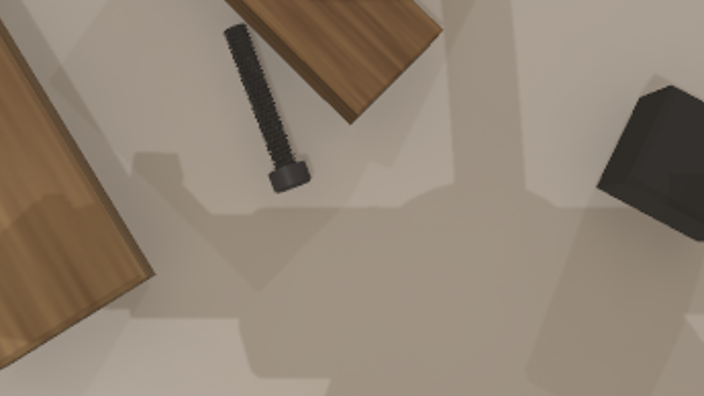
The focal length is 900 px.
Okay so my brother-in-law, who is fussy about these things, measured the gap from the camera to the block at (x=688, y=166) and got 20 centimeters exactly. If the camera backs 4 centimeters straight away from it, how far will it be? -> 24 centimeters
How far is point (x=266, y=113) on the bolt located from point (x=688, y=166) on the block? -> Roughly 9.4 centimeters
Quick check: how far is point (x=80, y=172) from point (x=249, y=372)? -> Roughly 6 centimeters
